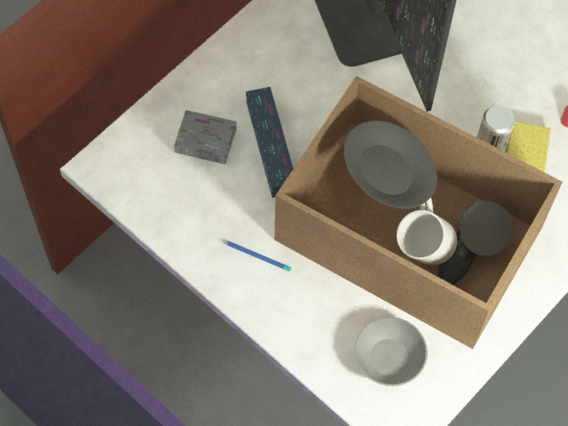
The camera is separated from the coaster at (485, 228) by 2.22 meters.
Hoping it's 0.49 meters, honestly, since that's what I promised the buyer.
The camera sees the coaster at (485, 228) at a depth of 2.22 meters.
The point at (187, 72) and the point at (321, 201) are 0.35 meters apart.
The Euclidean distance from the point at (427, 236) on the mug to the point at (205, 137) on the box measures 0.43 meters.
